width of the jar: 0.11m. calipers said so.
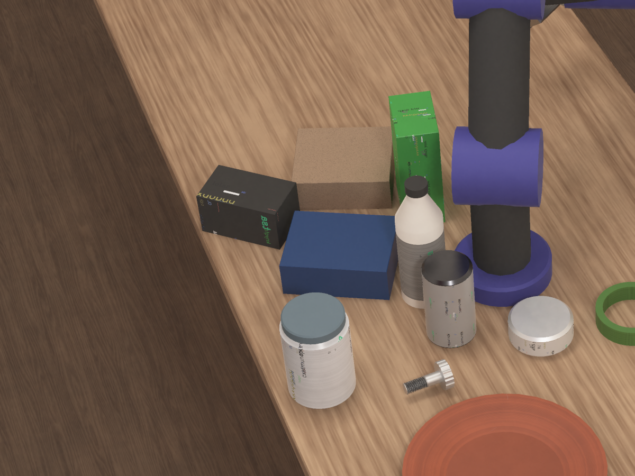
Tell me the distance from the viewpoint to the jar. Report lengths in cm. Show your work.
Actual size ≈ 11.0 cm (as stated)
Edges: (283, 355), (351, 345)
Apparent size = √((351 − 283)² + (355 − 345)²) = 69 px
Focal length ≈ 2070 px
Depth = focal length × actual size ÷ apparent size = 2070 × 11.0 ÷ 69 = 330.0 cm
